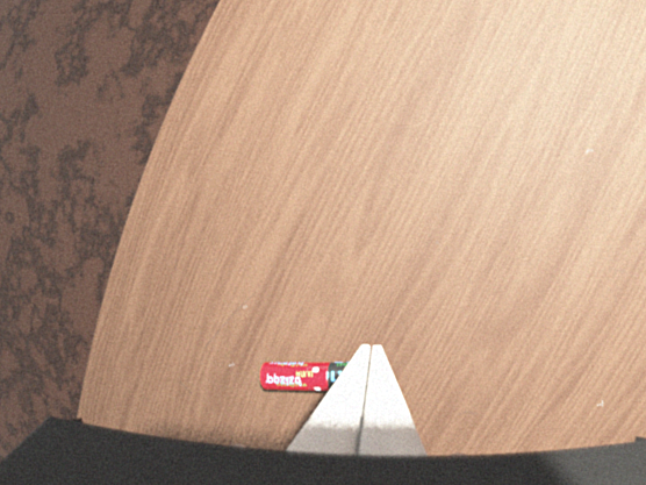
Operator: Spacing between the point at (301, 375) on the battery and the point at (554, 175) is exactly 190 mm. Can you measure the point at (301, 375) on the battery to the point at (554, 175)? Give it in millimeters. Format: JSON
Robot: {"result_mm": 190}
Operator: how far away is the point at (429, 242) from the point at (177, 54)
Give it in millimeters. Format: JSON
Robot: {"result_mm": 1612}
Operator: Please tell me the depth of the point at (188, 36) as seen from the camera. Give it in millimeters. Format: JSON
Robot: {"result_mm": 1586}
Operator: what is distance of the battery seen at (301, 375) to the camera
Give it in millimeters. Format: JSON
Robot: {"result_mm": 284}
